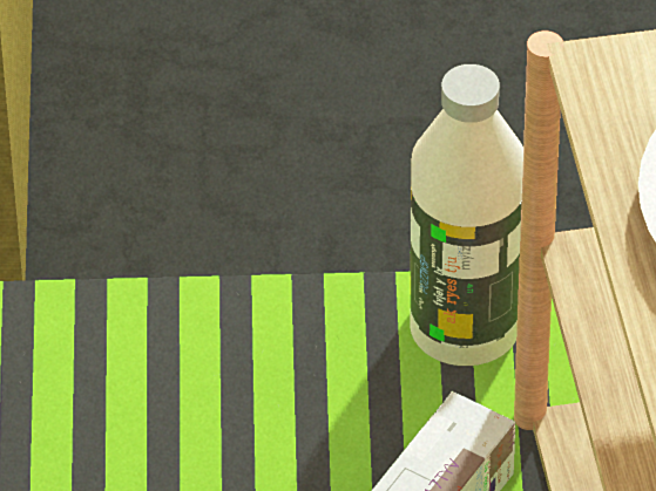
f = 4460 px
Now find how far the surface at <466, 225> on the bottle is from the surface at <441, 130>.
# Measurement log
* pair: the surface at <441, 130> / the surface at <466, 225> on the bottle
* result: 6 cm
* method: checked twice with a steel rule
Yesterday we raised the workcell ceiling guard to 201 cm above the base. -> 6 cm
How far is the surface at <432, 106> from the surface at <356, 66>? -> 8 cm
